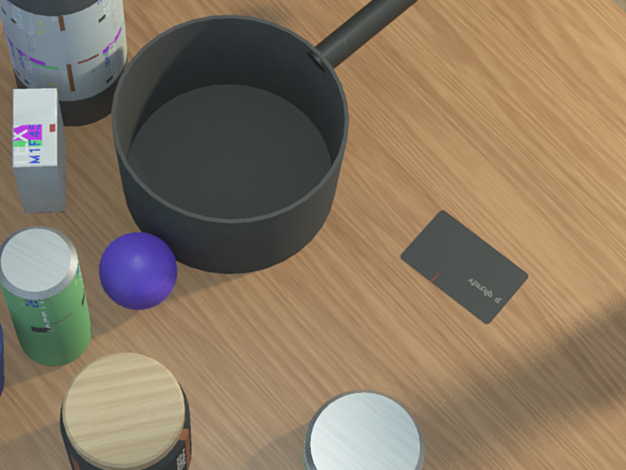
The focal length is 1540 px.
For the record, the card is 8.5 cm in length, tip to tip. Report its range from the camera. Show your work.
Real size = 8.5 cm (from the question)
Edges: (420, 232), (508, 300)
Size in the image = √((508 − 420)² + (300 − 232)²) = 111 px
Depth = focal length × real size / size in the image = 1540 × 8.5 / 111 = 117.9 cm
